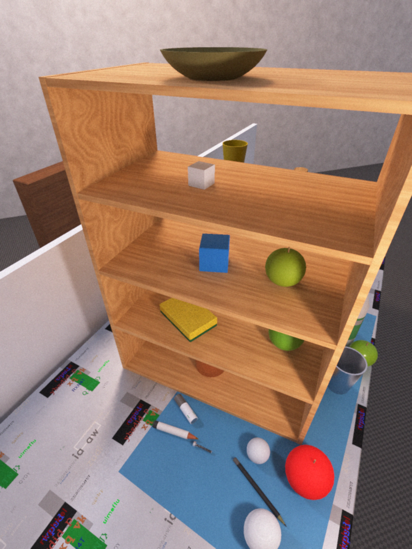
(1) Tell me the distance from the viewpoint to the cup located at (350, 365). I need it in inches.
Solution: 26.9
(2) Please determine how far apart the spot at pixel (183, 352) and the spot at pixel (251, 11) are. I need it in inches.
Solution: 109
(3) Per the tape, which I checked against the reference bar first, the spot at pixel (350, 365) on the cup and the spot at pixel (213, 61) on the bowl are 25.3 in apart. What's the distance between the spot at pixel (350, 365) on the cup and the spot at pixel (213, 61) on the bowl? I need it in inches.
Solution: 25.3
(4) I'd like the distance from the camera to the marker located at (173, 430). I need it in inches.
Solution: 23.8
